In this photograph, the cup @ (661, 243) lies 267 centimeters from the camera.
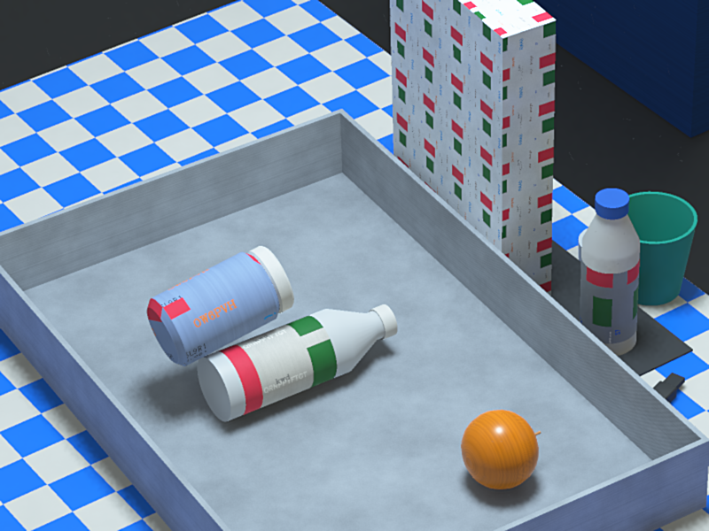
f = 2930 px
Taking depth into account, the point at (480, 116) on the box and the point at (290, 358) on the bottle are 28 centimeters apart.
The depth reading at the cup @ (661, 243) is 267 centimeters.
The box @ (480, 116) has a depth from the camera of 263 centimeters.
